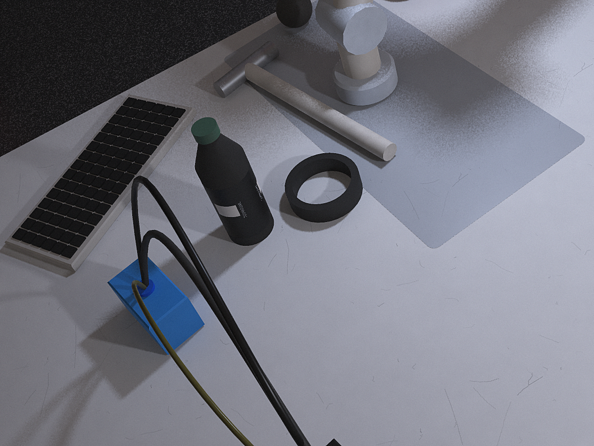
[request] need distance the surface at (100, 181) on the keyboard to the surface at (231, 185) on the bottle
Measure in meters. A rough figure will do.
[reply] 0.29 m
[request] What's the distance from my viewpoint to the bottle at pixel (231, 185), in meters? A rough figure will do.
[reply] 0.94 m
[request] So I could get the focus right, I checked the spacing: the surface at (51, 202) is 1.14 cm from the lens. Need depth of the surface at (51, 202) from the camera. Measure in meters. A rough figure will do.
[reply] 1.14 cm can't be right. It looks like about 1.14 m.
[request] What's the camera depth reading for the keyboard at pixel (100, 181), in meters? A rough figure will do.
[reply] 1.14 m
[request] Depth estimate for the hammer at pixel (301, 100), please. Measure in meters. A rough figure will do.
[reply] 1.13 m
